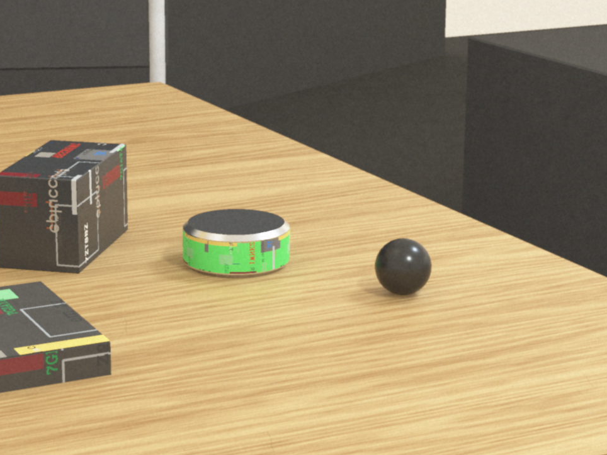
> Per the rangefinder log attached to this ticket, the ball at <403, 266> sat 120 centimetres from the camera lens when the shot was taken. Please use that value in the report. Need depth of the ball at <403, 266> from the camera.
The depth is 120 centimetres.
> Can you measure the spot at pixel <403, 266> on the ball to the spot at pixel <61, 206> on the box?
I get 26.5 centimetres.
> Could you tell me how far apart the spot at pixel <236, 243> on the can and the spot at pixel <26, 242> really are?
16.4 centimetres
